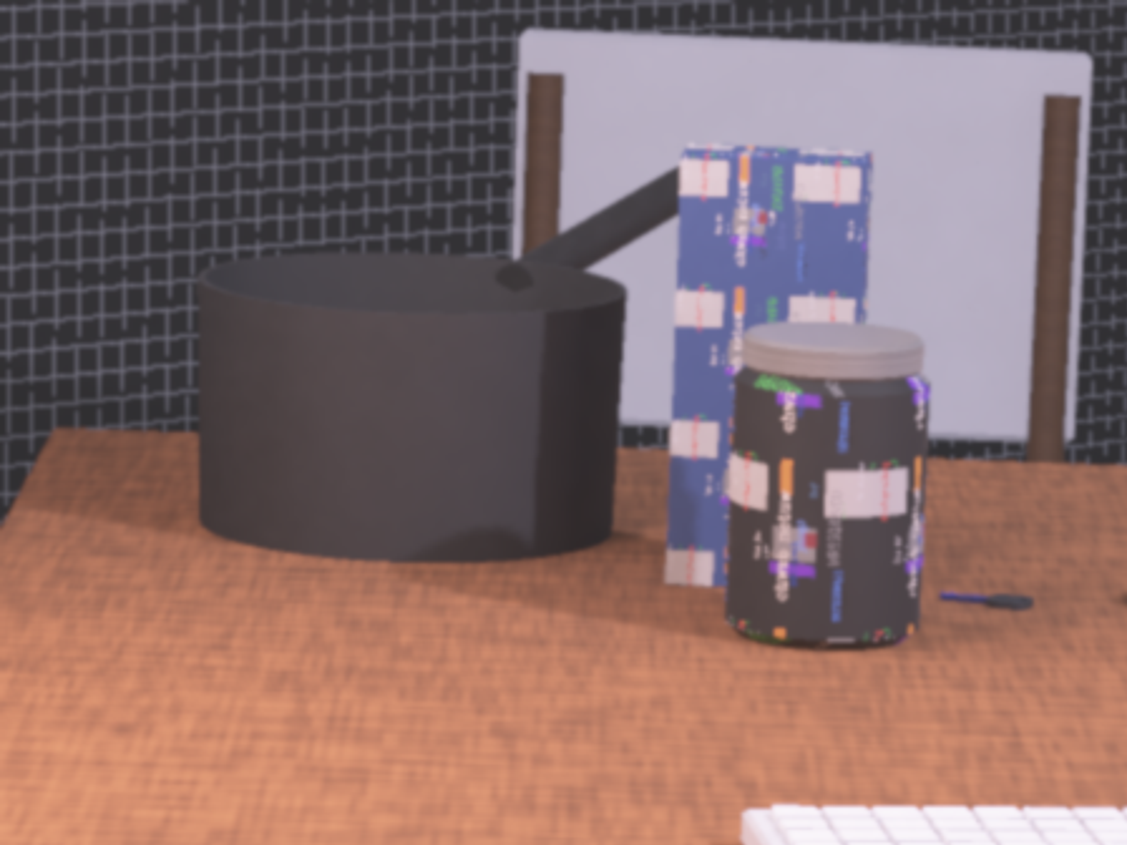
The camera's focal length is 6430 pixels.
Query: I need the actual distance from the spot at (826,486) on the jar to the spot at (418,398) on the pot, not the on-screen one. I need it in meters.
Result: Roughly 0.25 m
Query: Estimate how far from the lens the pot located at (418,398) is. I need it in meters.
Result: Roughly 2.91 m
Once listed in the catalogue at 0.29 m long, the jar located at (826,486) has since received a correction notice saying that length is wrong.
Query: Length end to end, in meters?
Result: Roughly 0.14 m
